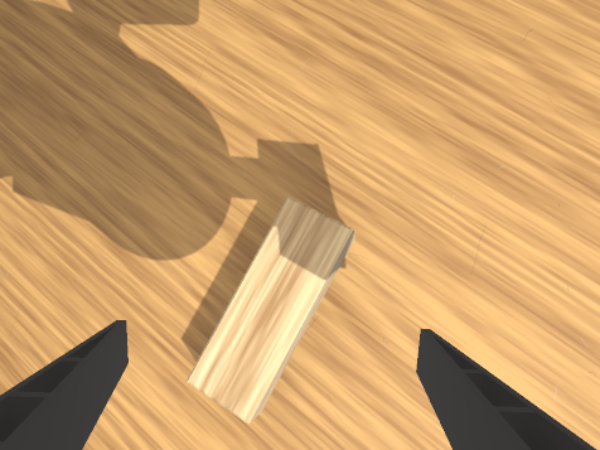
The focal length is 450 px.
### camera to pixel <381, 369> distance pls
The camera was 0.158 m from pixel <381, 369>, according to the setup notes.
0.158 m

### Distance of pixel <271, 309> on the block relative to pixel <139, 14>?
approximately 0.147 m

